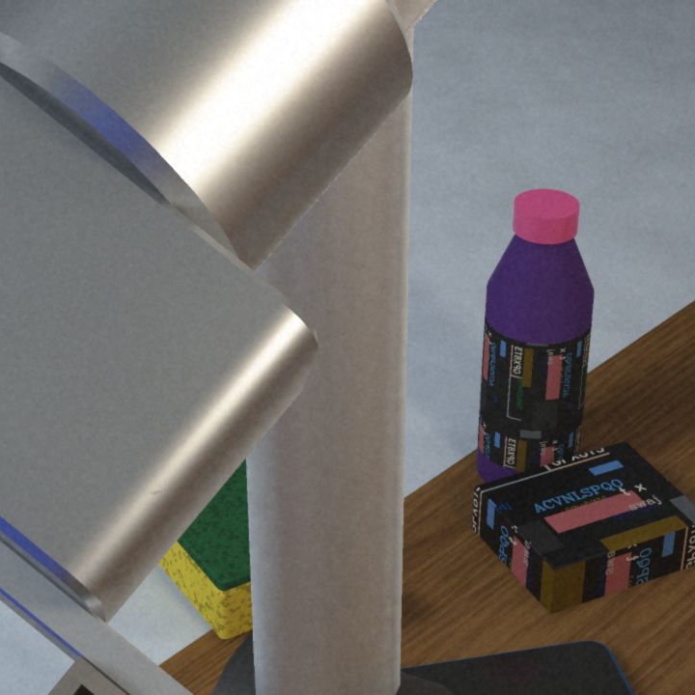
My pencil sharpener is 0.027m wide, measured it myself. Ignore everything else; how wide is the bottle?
0.049m
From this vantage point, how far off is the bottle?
0.827m
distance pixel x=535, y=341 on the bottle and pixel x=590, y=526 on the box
0.089m
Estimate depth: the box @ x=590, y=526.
0.811m
